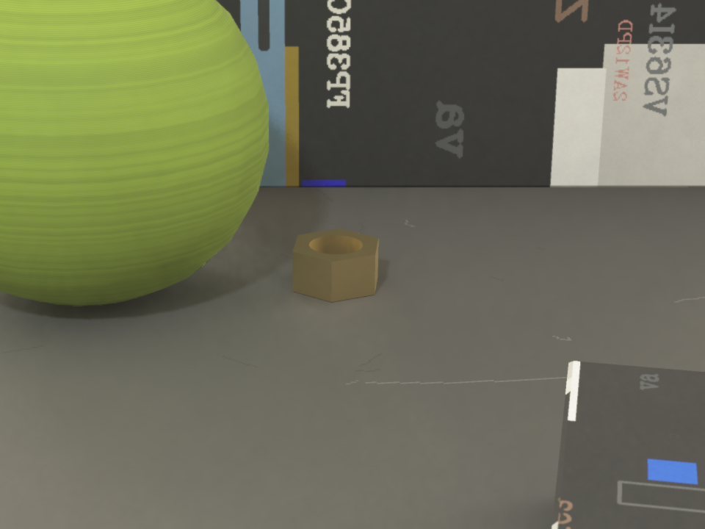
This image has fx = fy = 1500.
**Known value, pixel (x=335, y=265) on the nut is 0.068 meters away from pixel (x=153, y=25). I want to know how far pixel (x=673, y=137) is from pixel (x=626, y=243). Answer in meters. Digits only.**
0.049

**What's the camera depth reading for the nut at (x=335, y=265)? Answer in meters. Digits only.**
0.329

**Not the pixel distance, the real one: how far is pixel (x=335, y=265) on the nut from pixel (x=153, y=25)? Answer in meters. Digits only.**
0.068

